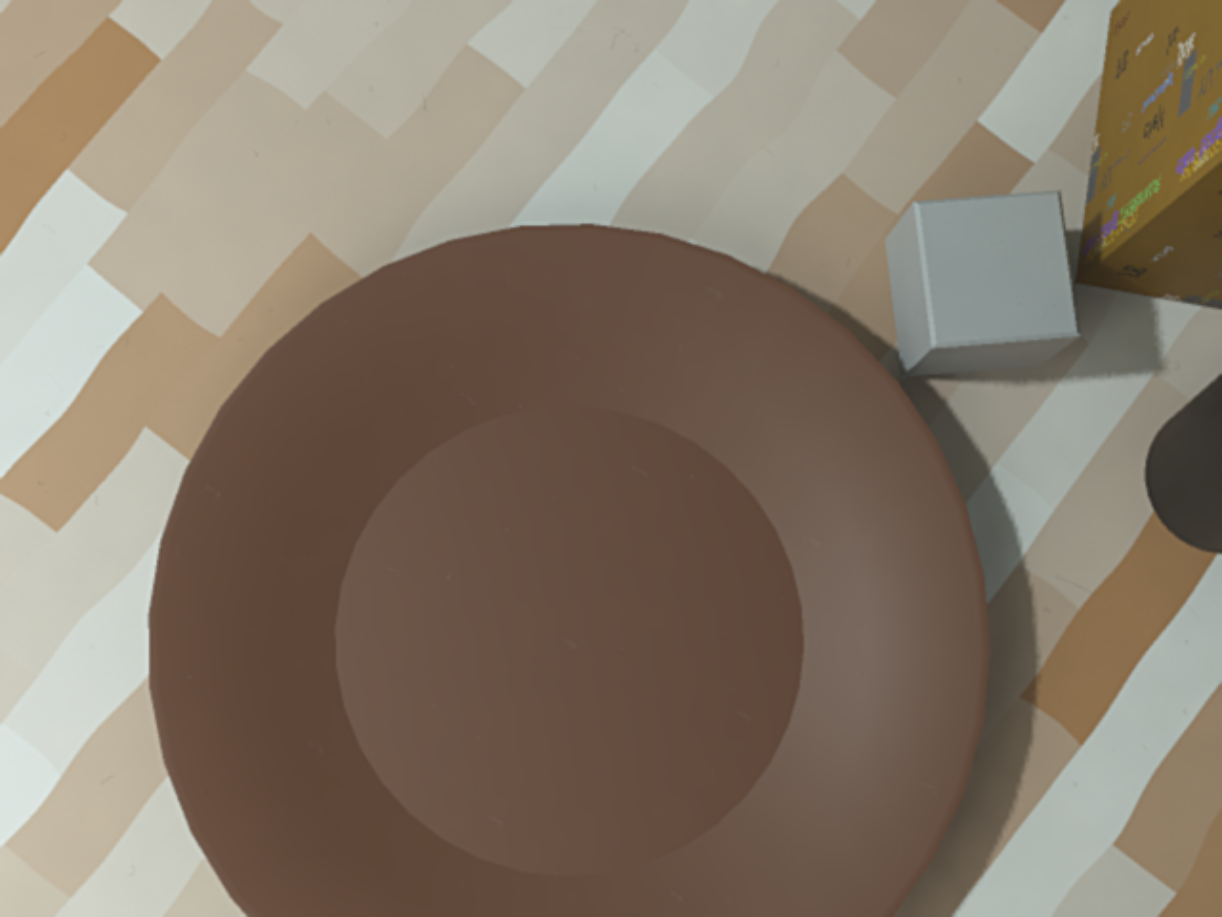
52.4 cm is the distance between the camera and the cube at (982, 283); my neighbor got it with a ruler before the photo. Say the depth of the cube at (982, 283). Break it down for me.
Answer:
Distance = 52.4 cm (from the question)
Answer: 52.4 cm
